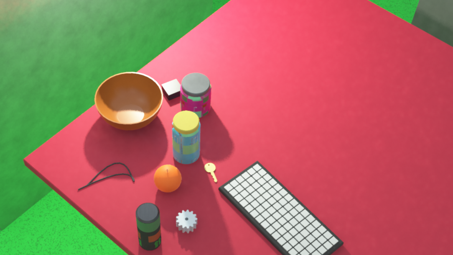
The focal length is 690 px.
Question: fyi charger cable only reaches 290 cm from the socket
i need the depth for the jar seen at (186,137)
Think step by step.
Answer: True size: about 6.7 cm
Opposite edges: (172, 137), (199, 137)
Size in the image = 199 - 172 = 27 px
Depth = focal length * true size / size in the image = 690 * 6.7 / 27 = 171.2 cm
